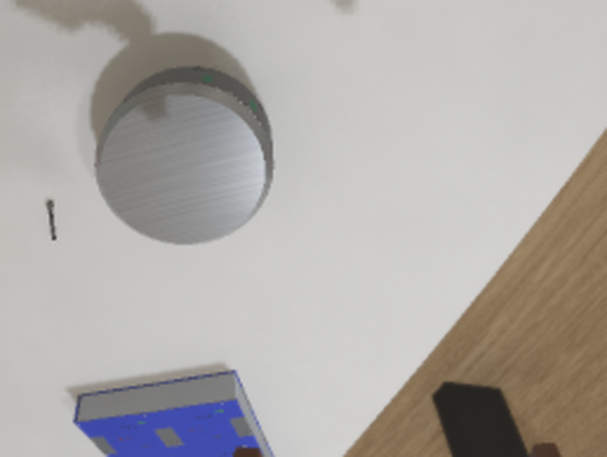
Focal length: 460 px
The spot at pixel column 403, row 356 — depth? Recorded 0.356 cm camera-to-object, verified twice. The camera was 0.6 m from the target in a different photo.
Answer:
It looks closer to 0.356 m, so I'd double-check that 0.356 cm.
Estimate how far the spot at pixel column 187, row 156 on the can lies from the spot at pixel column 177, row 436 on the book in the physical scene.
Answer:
0.249 m
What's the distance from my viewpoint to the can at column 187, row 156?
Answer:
0.202 m
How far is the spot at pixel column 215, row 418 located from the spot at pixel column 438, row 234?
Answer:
0.216 m
